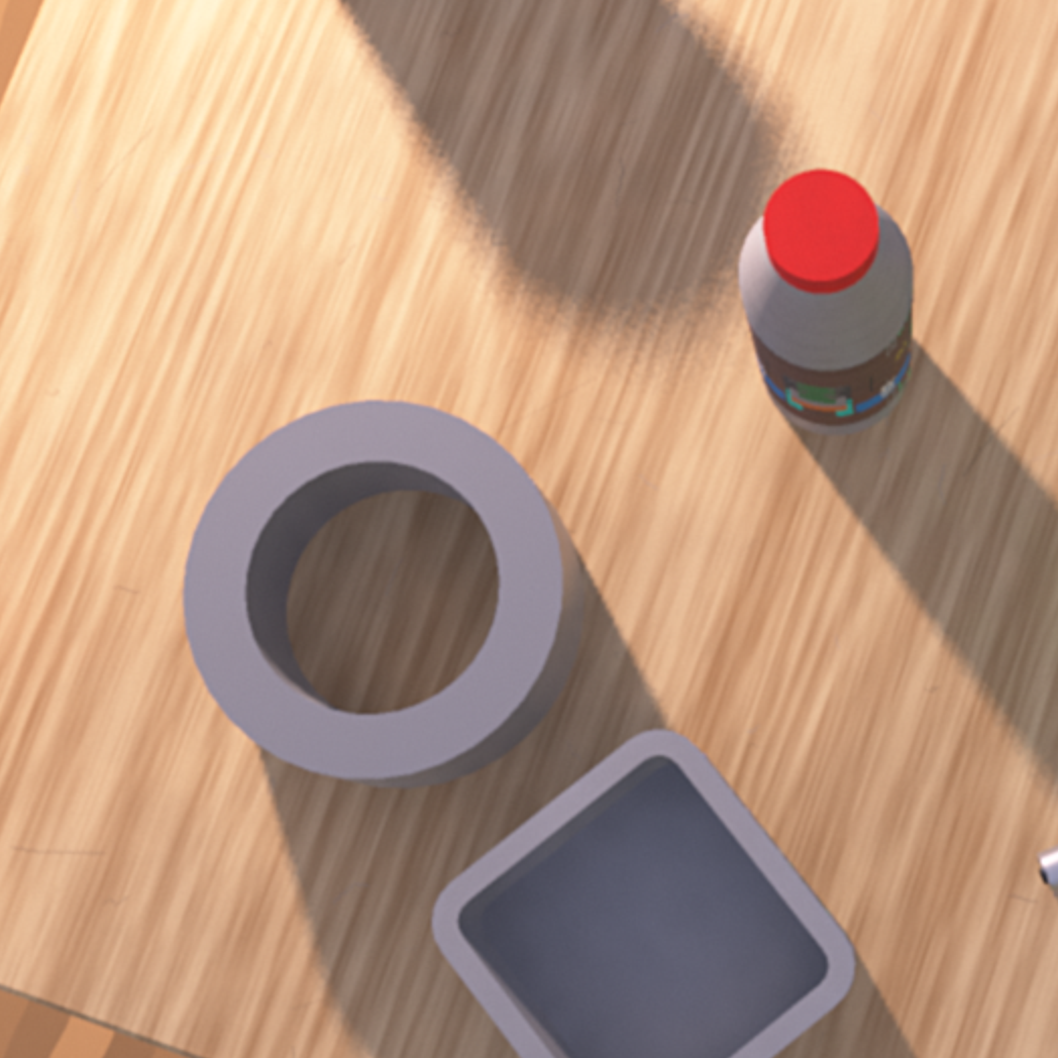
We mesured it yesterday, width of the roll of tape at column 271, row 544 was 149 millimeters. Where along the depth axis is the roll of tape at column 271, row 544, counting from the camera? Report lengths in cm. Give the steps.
Physical size = 14.9 cm, as given
Edge pixels: (242, 458), (522, 738)
Apparent size = √((522 - 242)² + (738 - 458)²) = 396 px
Focal length ≈ 2360 px
Depth = focal length · physical size / apparent size = 2360 · 14.9 / 396 = 88.8 cm
